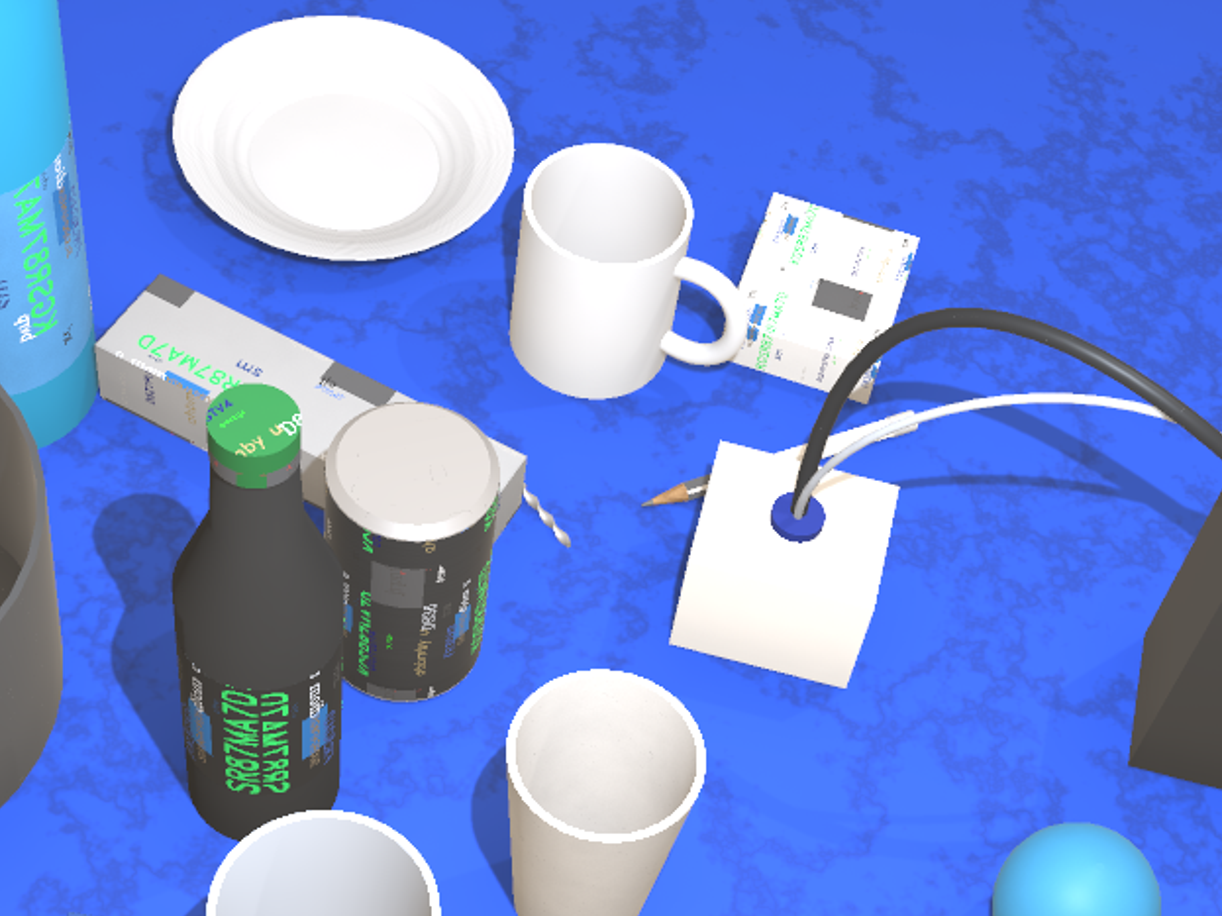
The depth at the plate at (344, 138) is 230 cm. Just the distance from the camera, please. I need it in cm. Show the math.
Depth = 230.0 cm (given)
So the depth is 230.0 cm.
